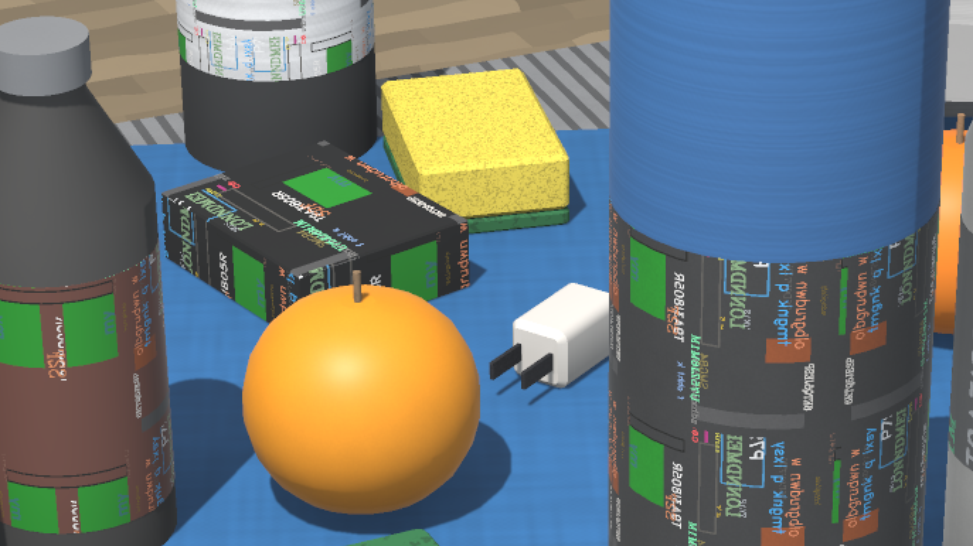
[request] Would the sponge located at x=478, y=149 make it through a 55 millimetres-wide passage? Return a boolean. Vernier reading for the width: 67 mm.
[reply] false
